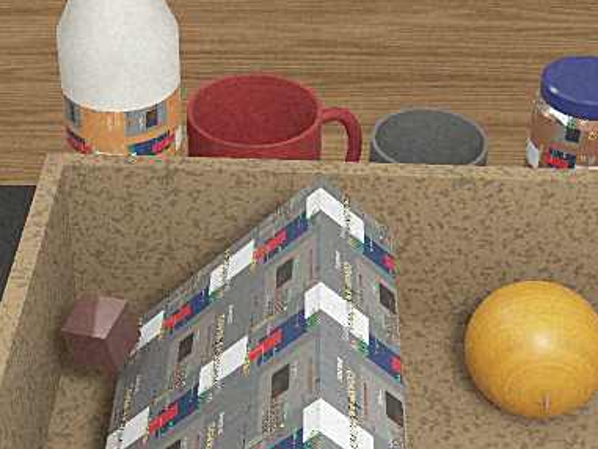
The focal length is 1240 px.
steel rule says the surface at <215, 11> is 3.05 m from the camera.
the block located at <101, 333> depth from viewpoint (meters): 0.8
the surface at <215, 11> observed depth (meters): 3.05
